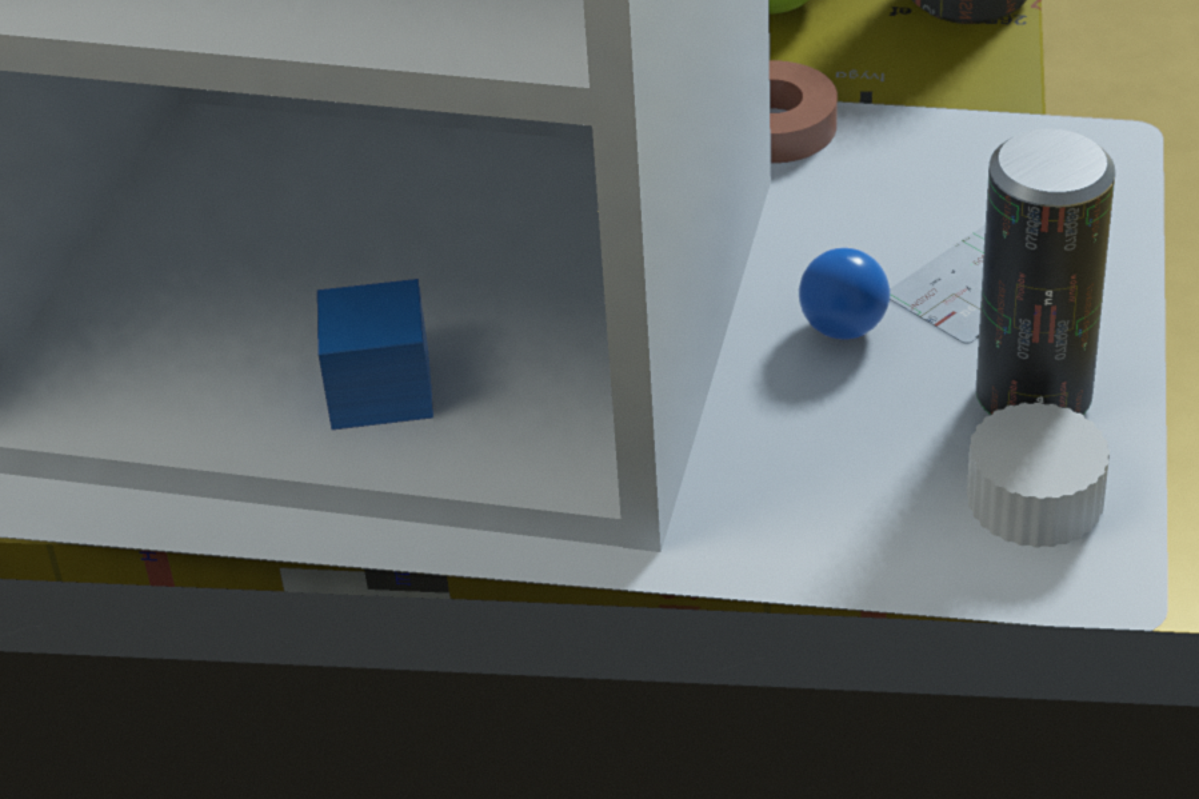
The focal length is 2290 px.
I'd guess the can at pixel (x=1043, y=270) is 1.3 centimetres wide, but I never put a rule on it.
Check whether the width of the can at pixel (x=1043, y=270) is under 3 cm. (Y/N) N
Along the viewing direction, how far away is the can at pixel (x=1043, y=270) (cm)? 96.1 cm, roughly.
